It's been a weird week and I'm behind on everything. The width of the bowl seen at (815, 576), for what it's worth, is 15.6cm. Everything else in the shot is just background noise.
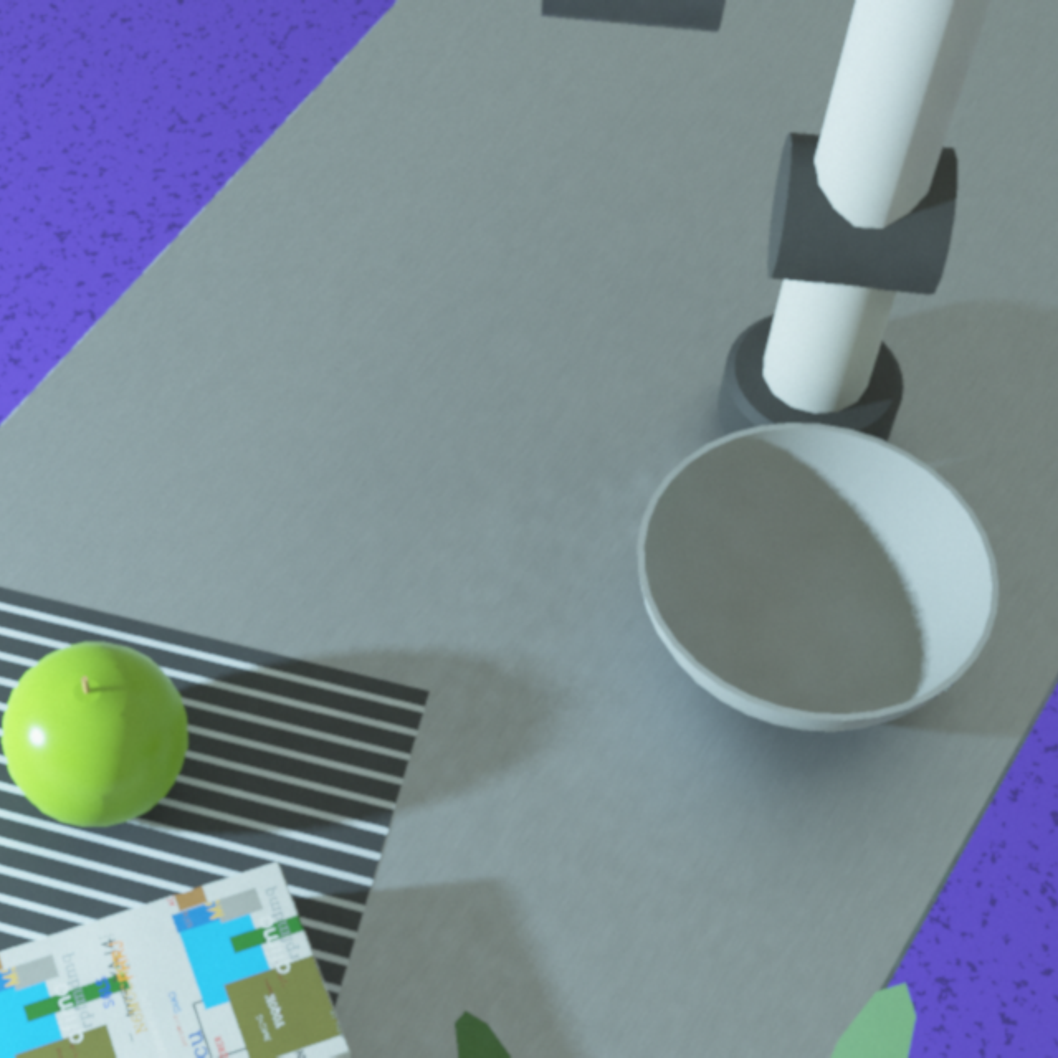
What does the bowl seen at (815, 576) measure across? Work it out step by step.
Actual size ~ 15.6 cm (given)
Answer: 15.6 cm
